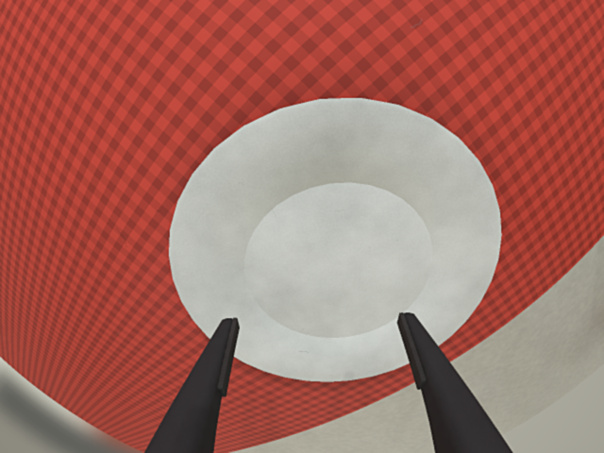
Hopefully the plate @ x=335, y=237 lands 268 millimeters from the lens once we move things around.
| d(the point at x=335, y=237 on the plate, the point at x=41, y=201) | 228 millimeters |
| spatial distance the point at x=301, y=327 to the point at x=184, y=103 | 172 millimeters |
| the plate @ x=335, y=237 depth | 177 millimeters |
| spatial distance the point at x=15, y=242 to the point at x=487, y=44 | 402 millimeters |
